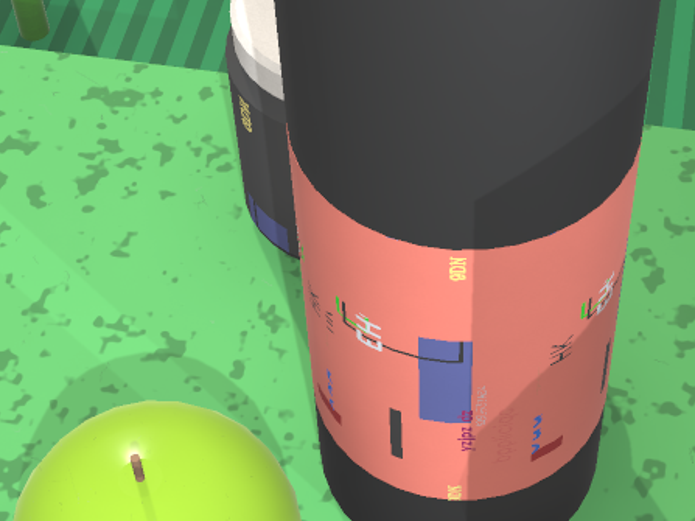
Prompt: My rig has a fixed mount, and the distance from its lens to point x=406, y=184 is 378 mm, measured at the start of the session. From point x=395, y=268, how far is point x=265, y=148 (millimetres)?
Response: 150 mm

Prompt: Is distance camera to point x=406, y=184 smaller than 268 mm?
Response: no

